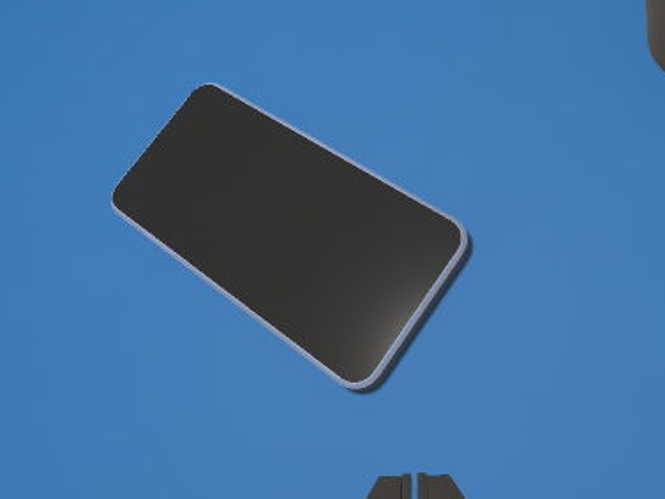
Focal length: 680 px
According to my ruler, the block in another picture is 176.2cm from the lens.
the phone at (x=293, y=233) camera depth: 27.3cm
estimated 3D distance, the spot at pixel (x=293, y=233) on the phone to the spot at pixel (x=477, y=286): 7.6cm
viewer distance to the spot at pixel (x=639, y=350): 22.1cm
